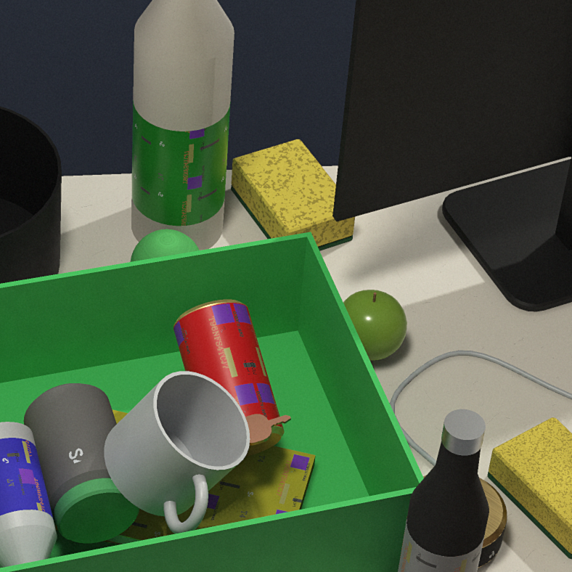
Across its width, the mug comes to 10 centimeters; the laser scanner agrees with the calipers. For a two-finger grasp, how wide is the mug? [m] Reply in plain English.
0.1 m

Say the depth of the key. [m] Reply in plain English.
1.88 m from the camera.

